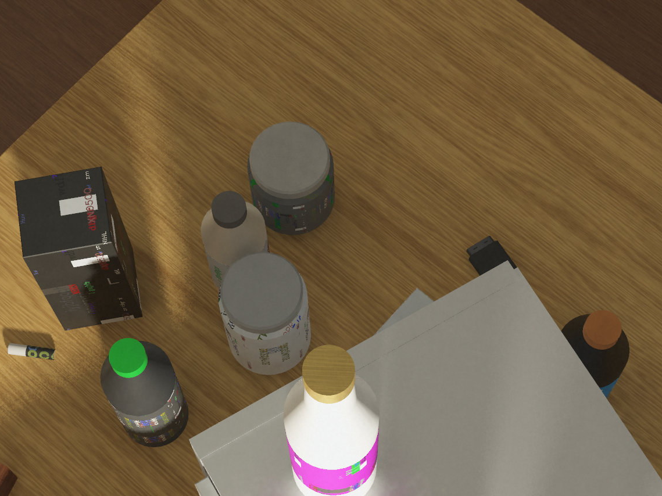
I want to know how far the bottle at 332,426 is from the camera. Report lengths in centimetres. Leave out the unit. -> 88
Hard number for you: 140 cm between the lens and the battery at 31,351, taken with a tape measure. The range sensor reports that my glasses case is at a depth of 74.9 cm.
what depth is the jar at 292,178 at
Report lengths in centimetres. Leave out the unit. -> 136.5
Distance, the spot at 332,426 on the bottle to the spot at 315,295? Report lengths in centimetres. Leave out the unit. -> 54
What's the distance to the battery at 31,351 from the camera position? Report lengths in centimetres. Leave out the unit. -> 140
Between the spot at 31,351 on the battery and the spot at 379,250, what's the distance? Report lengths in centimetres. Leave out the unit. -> 34.8
